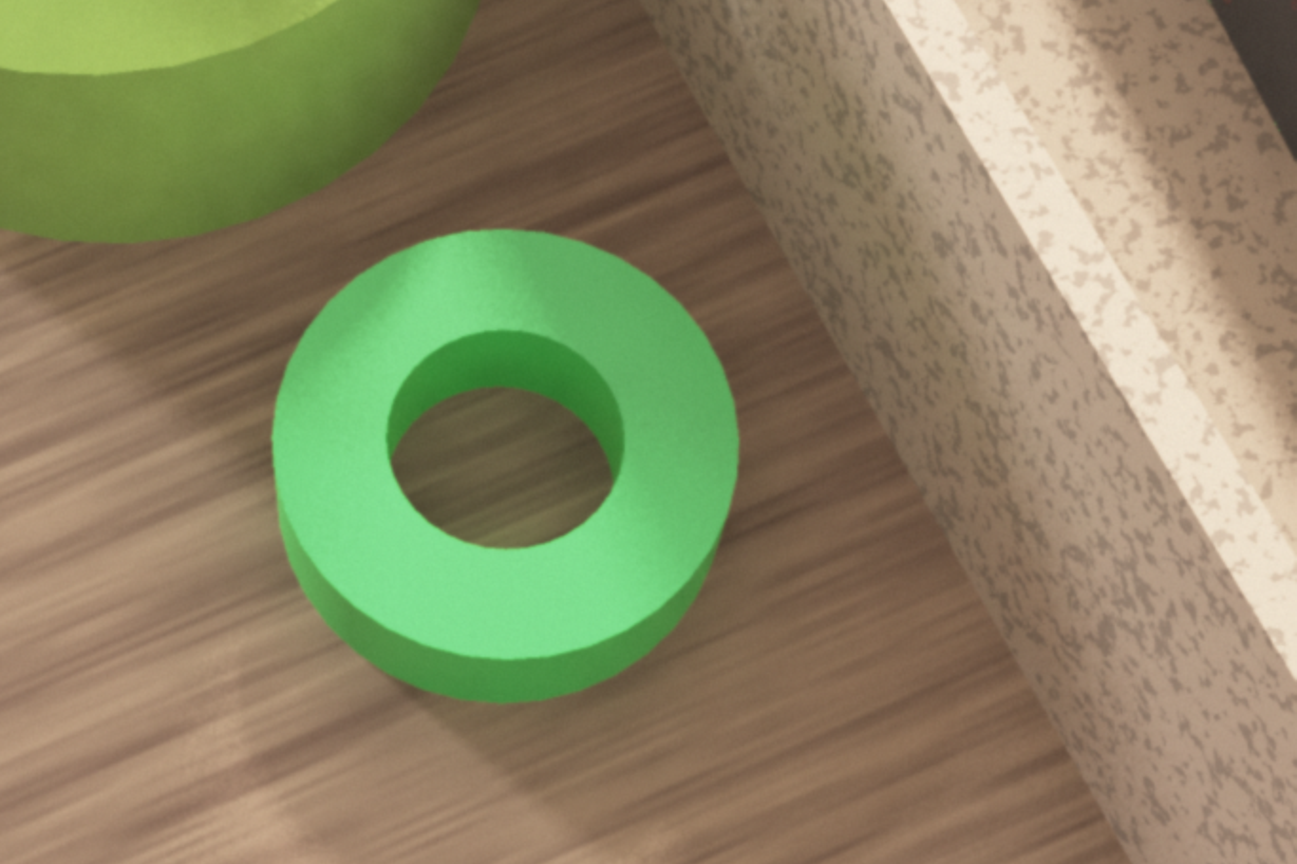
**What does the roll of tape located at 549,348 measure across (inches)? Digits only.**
2.4

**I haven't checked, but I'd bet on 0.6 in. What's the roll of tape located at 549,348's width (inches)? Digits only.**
2.4

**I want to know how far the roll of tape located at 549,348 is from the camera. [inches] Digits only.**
15.5

